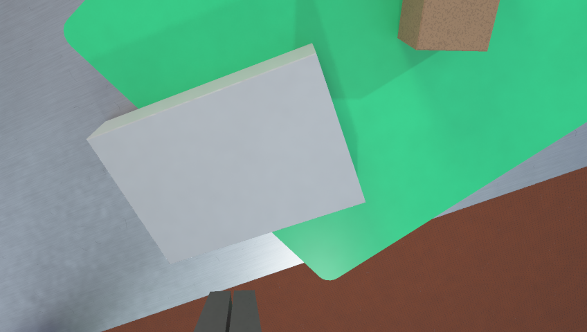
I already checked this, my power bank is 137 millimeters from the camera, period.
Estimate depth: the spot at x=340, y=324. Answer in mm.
Estimated at 1635 millimeters.
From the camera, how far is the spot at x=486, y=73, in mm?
I'd estimate 298 millimeters.
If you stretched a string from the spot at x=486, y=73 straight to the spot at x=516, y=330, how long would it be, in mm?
About 1780 millimeters.
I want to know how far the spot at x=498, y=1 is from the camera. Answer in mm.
It's about 233 millimeters away.
